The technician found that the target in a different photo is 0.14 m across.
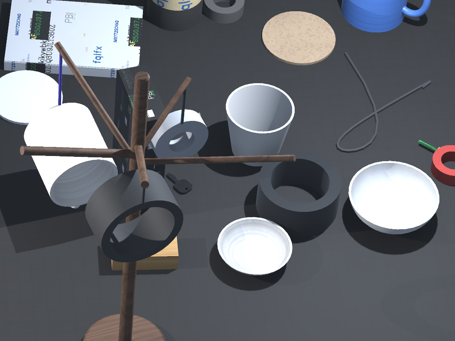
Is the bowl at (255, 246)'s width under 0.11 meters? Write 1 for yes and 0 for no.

1

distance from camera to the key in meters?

3.12 meters.

